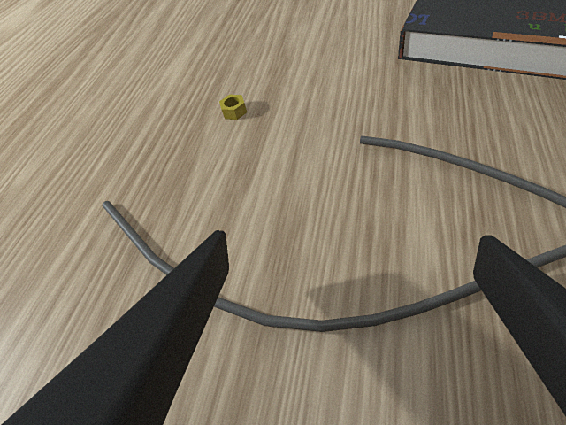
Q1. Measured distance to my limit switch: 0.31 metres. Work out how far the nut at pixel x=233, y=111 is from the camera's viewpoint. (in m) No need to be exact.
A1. approx. 0.2 metres

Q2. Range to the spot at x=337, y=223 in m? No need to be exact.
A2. approx. 0.15 metres

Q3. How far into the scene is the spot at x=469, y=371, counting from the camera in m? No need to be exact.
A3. approx. 0.11 metres

